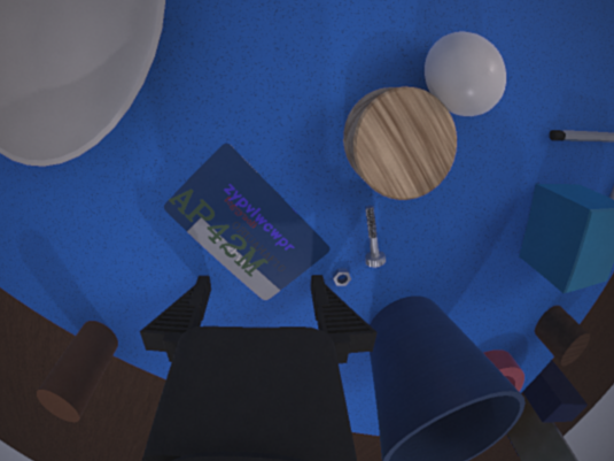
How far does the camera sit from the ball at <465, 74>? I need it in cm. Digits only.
12
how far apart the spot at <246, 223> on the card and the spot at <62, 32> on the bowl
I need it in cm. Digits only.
15.7
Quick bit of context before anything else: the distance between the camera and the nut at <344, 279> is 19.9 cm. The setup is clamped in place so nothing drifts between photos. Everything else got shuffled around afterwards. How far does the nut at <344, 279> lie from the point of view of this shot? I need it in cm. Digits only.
19.9
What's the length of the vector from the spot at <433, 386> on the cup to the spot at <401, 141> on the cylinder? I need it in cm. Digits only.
11.5
